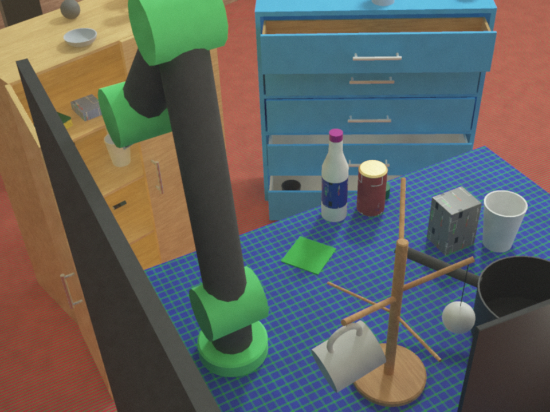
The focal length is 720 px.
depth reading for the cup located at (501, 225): 1.53 m
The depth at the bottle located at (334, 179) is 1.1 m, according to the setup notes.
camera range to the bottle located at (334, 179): 1.1 m
